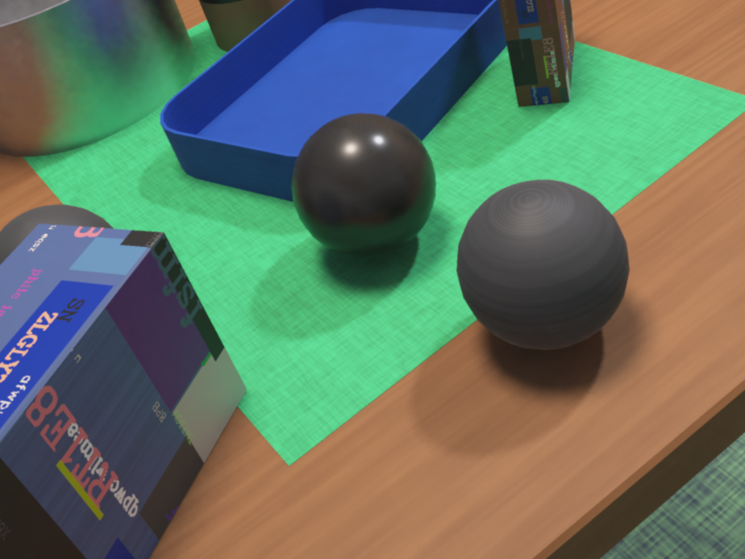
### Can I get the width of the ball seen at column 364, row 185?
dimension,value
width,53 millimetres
53 millimetres

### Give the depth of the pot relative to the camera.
444 millimetres

